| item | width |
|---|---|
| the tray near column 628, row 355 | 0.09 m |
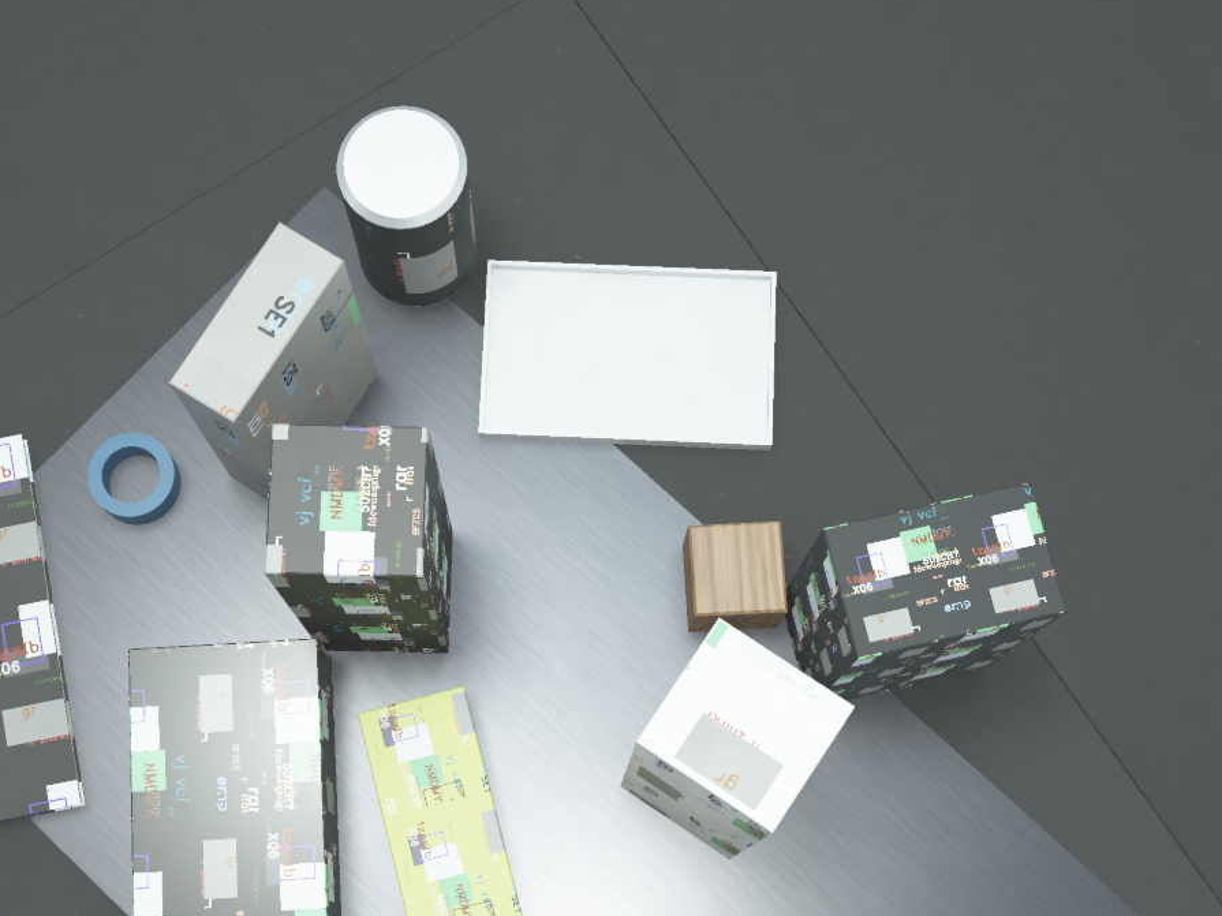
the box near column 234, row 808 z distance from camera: 0.831 m
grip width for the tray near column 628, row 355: 0.09 m
